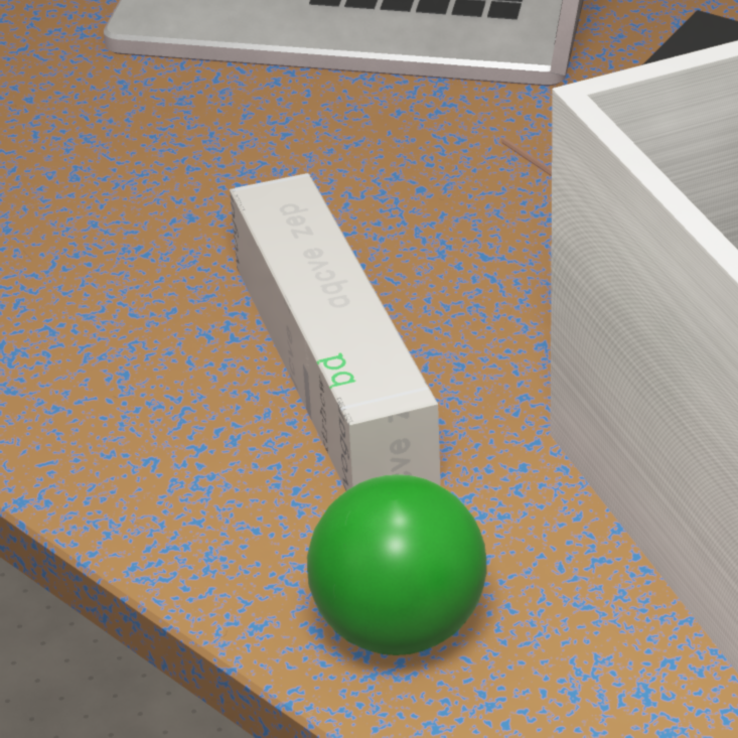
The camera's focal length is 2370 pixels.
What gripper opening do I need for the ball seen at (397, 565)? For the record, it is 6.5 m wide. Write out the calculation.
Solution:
6.5 m can't be right, so I'll go by the picture.
Distance from the camera ≈ 86.6 cm
Edges: (316, 604), (477, 524)
Size in pixels = sqrt((477 - 316)^2 + (604 - 524)^2) = 180 px
True size = distance from the camera * size in pixels / focal length = 86.6 * 180 / 2370 = 6.6 cm
